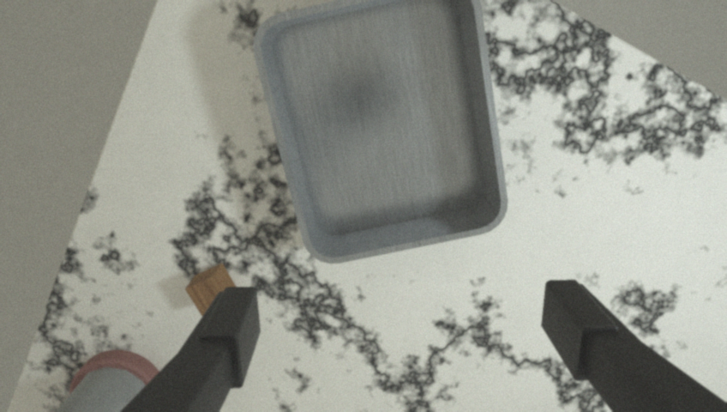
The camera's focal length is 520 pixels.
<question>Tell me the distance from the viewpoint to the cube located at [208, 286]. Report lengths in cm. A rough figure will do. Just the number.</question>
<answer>47</answer>
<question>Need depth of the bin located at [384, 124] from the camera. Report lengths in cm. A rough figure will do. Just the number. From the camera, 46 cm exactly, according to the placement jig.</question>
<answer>46</answer>
